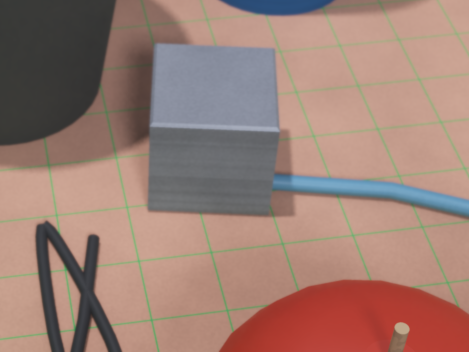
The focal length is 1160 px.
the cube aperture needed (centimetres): 3.3
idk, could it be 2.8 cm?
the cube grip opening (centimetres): 3.3
